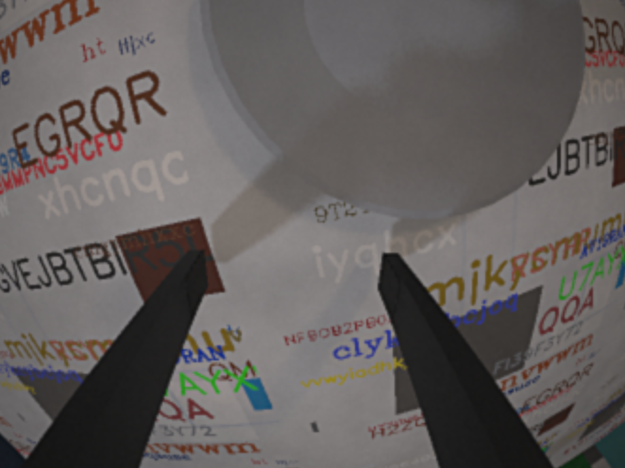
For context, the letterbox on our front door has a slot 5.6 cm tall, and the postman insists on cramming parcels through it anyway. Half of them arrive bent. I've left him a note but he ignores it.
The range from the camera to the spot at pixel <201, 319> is 14.8 cm.
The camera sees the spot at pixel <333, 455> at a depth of 20.6 cm.
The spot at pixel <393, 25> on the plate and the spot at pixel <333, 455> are 26 cm apart.
